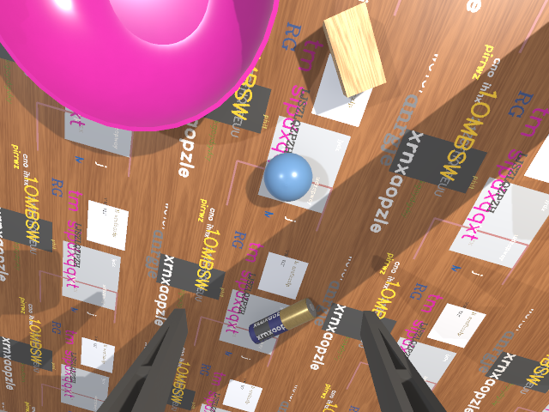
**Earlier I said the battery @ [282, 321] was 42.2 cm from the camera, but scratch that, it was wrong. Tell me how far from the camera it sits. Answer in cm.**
33 cm

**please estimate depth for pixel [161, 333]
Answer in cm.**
11.2 cm

